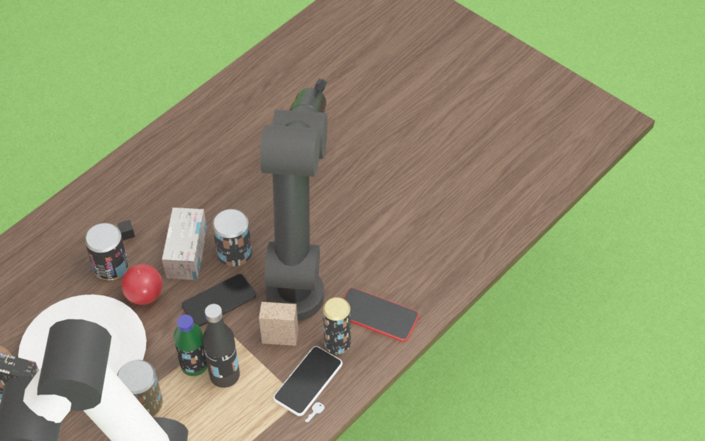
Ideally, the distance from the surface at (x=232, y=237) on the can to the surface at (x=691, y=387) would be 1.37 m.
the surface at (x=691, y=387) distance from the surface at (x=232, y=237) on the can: 1.53 m
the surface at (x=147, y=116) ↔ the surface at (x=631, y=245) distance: 1.59 m
